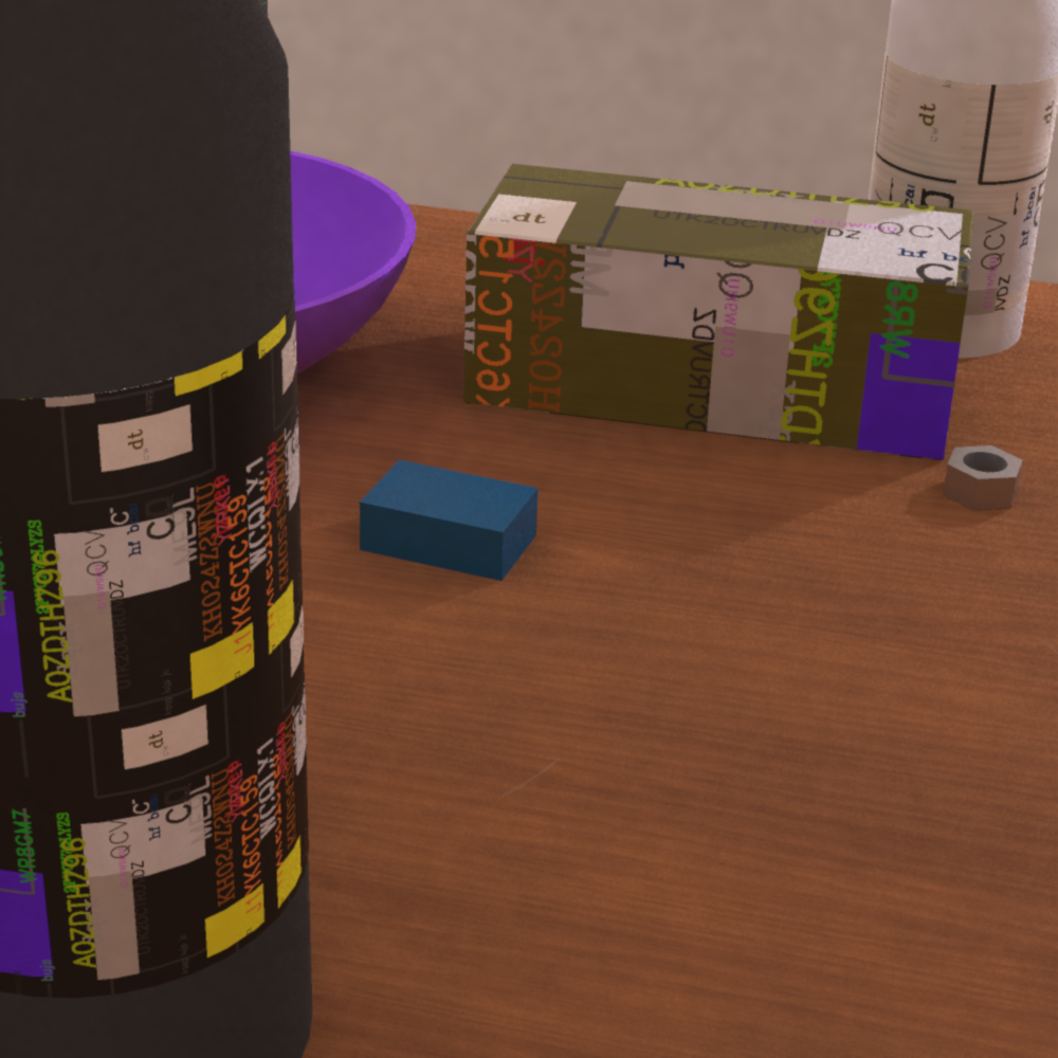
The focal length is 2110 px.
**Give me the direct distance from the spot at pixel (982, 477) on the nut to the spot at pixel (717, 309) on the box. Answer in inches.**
Approx. 3.5 inches.

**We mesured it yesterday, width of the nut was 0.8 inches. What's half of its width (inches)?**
0.4 inches.

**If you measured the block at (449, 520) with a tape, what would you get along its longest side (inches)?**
Approx. 1.9 inches.

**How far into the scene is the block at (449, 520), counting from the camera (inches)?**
Approx. 21.9 inches.

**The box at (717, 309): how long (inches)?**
Approx. 5.8 inches.

